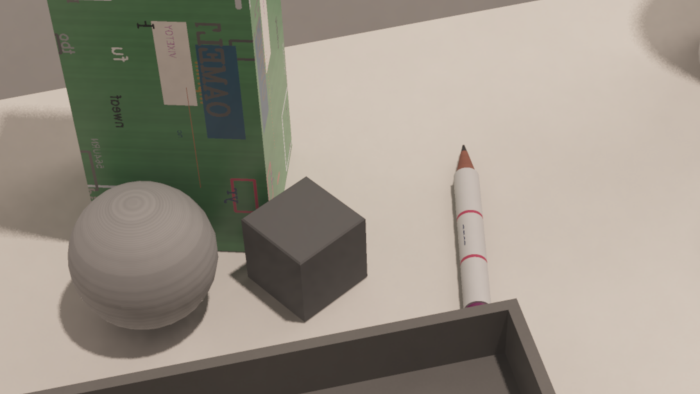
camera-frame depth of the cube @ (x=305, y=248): 0.542 m
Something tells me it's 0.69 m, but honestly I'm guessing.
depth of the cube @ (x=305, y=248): 0.542 m
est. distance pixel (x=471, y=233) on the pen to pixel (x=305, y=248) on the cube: 0.074 m
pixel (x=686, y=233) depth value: 0.588 m
